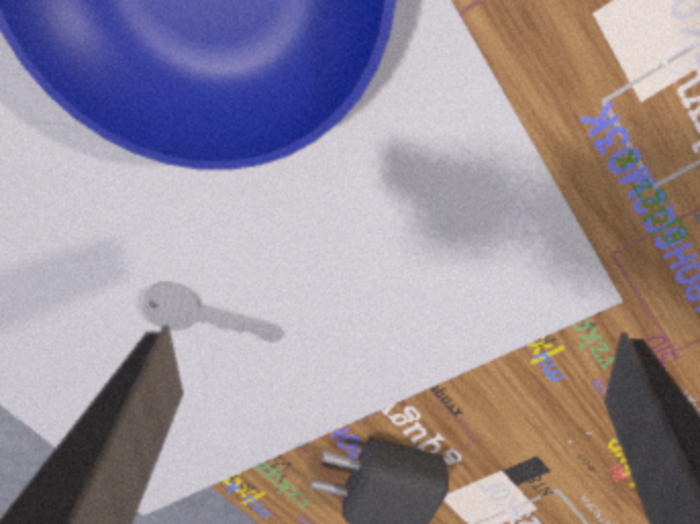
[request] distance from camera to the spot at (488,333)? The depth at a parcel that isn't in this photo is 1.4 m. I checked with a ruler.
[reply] The depth is 0.256 m.
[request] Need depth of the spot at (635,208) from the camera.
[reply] Around 0.223 m.
